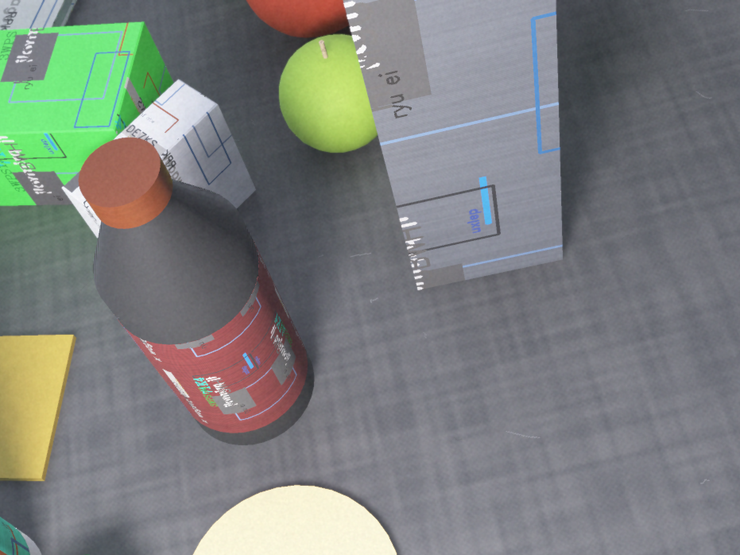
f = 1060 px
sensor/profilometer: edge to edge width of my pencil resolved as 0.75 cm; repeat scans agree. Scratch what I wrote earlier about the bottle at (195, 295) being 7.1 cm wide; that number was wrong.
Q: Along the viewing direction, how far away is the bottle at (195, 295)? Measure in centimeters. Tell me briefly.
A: Measured from the camera, the bottle at (195, 295) is 39.5 centimeters away.
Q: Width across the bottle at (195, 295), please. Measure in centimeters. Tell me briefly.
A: The width of the bottle at (195, 295) is 6 centimeters.
